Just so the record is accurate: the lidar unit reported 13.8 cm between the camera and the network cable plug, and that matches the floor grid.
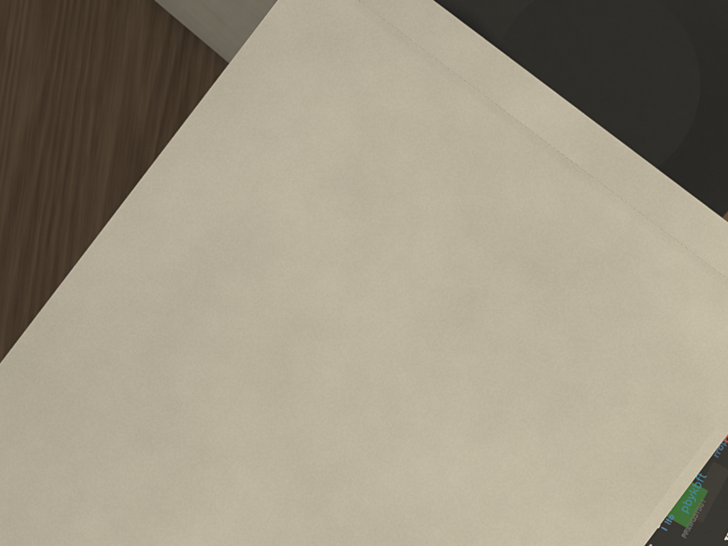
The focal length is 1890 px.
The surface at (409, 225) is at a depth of 54.9 cm.
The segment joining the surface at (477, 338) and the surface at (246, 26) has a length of 39.6 cm.
